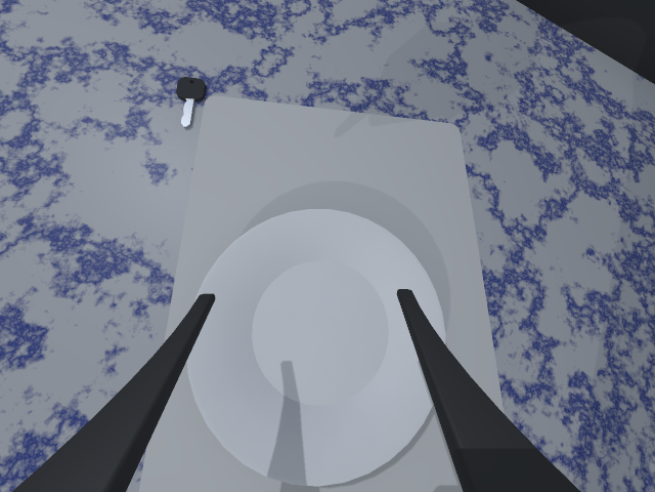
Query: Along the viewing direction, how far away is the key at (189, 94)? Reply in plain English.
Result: About 0.239m from the camera.
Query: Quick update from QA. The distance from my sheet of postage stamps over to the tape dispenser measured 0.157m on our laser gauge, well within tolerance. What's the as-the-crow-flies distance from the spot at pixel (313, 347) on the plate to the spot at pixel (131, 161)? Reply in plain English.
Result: Roughly 0.219m.
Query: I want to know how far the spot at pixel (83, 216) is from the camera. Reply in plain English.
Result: Looks like 0.201m.
